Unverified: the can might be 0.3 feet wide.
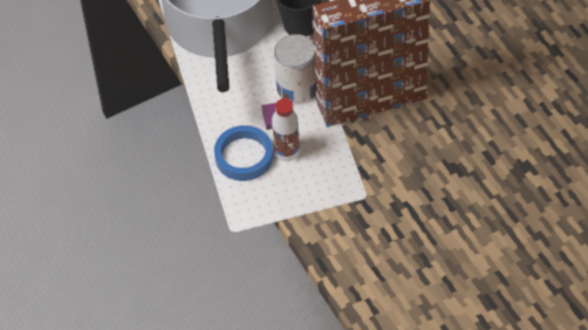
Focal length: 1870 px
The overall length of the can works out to 0.4 feet.
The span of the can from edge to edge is 0.2 feet.
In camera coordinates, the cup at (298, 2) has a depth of 11 feet.
